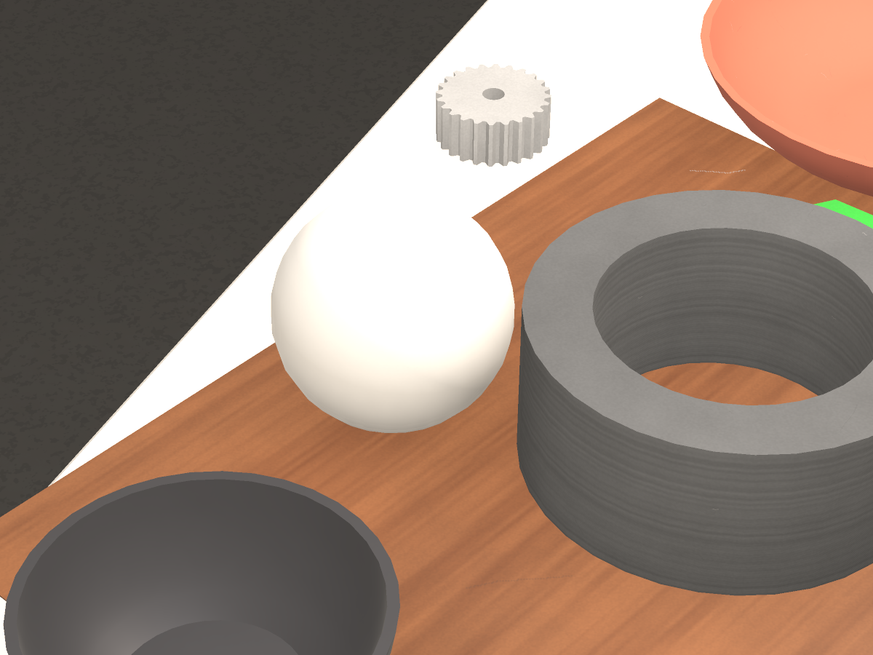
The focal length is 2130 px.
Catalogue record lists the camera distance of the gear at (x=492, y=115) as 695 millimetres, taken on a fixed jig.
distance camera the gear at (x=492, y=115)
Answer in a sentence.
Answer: Seen from the camera, the gear at (x=492, y=115) lies at a depth of 695 millimetres.
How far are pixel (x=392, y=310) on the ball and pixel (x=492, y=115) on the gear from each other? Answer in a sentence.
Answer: A straight line from pixel (x=392, y=310) on the ball to pixel (x=492, y=115) on the gear would be 161 millimetres long.
